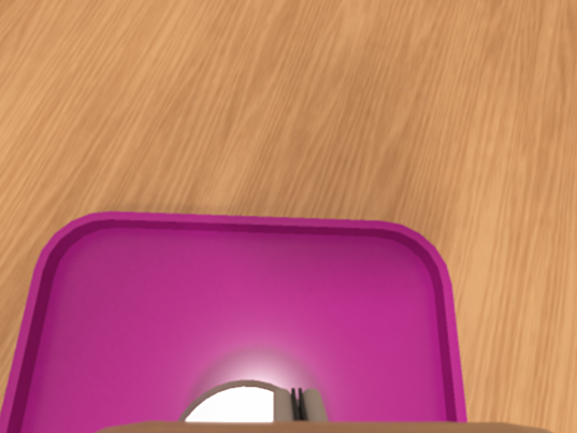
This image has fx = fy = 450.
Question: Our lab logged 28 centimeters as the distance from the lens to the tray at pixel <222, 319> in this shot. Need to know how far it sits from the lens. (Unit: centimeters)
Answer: 28 centimeters

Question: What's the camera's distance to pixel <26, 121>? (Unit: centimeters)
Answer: around 33 centimeters

